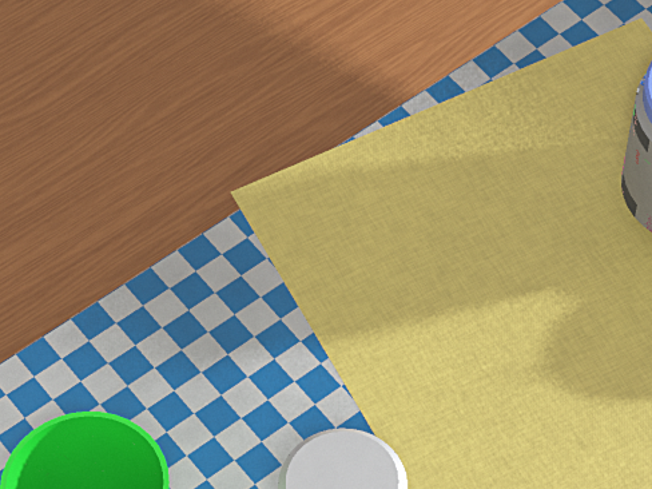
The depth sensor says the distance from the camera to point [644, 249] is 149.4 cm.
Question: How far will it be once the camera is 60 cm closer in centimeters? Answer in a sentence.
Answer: Going by the figure you gave, it's 89.4 cm.

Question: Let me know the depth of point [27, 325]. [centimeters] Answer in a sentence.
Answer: Seen from the camera, point [27, 325] lies at a depth of 242.7 cm.

